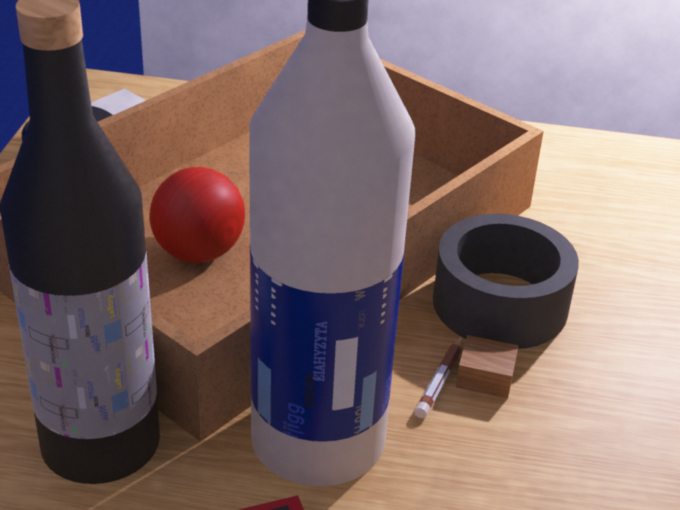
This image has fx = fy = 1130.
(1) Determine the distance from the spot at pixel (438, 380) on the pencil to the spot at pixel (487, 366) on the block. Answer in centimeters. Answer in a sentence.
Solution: A string stretched from the spot at pixel (438, 380) on the pencil to the spot at pixel (487, 366) on the block would measure 3.4 cm.
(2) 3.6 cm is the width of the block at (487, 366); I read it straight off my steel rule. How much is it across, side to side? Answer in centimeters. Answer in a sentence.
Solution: The width across the block at (487, 366) works out to 3.6 cm.
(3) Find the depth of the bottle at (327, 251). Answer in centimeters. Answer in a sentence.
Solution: The distance between the lens and the bottle at (327, 251) is 59.6 cm.
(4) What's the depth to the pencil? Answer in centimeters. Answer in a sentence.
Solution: The depth of the pencil is 77.6 cm.
